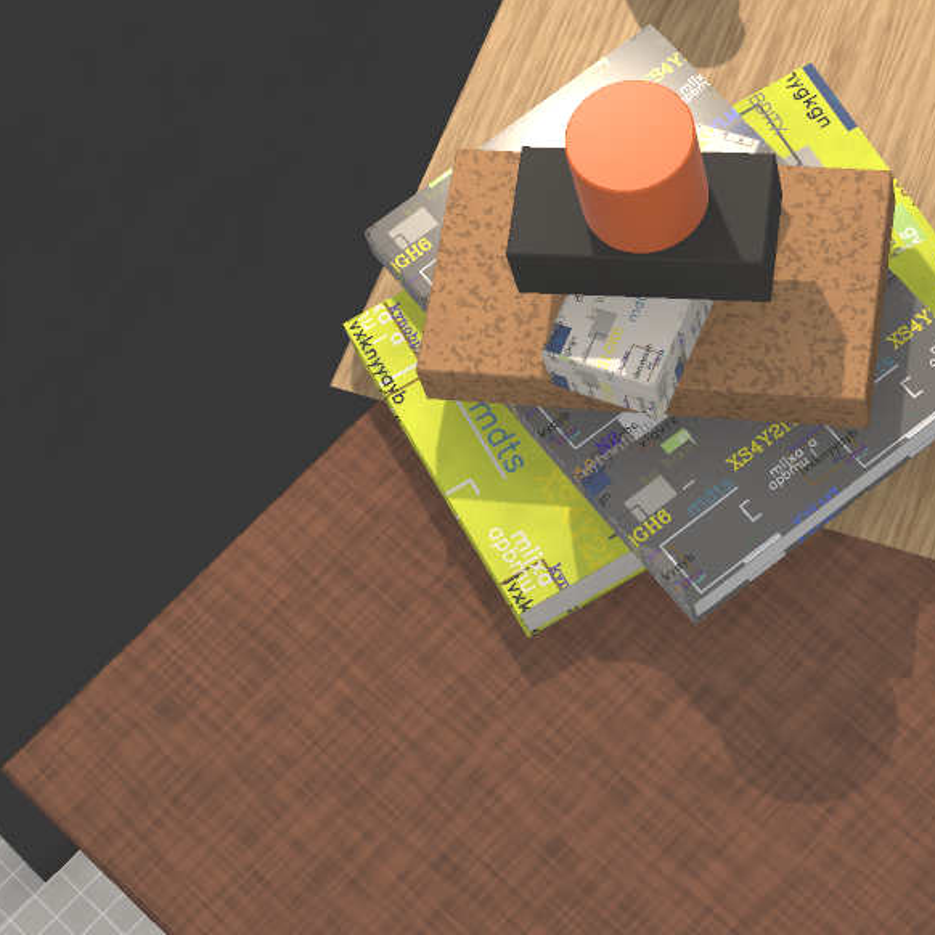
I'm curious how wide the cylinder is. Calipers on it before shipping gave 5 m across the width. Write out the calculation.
5 m can't be right, so I'll go by the picture.
Depth: about 127.7 cm
Endpoints: (573, 180), (699, 152)
Apparent size = sqrt((699 - 573)^2 + (180 - 152)^2) = 129 px
Focal length: about 3230 px
Real size = depth * apparent size / focal length = 127.7 * 129 / 3230 = 5.1 cm
